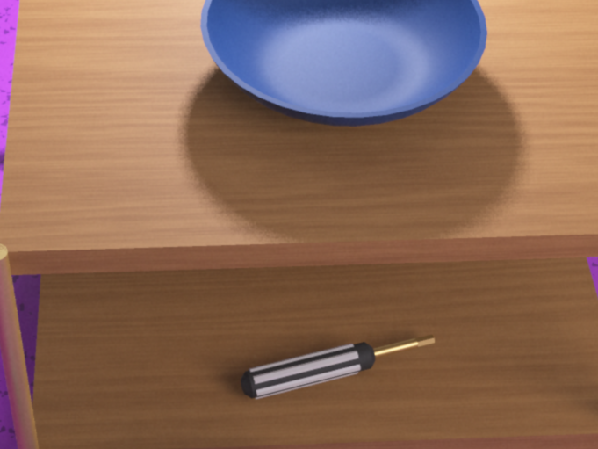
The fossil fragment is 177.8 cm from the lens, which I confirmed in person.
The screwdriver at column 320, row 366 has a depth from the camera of 75.5 cm.
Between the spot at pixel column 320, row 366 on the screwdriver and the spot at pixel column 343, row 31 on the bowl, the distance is 17.1 cm.
